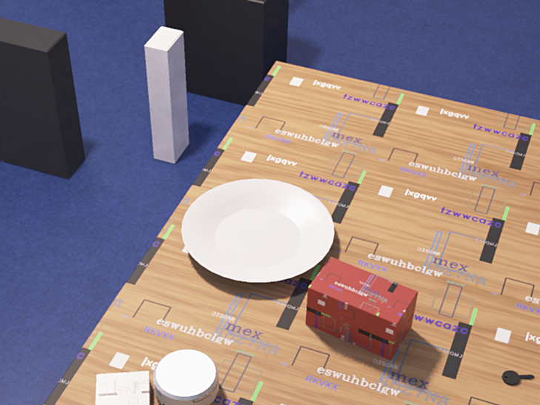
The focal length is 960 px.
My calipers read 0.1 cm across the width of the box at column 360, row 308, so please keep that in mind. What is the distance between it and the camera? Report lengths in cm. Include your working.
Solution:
0.1 cm can't be right, so I'll go by the picture.
Actual size ≈ 10.1 cm
Edge pixels: (345, 341), (373, 274)
Size in pixels = √((373 − 345)² + (341 − 274)²) = 73 px
Distance from the camera = focal length × actual size / size in pixels = 960 × 10.1 / 73 = 132.8 cm
